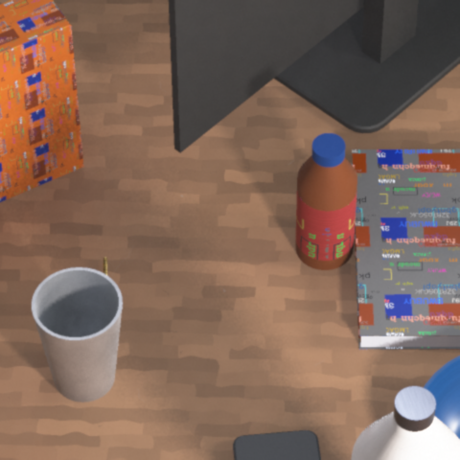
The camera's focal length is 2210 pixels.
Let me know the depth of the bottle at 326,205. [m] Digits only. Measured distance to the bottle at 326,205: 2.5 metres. 2.5
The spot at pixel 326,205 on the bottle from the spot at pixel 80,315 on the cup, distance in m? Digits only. 0.3
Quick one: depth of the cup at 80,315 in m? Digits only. 2.5
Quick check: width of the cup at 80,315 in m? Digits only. 0.1
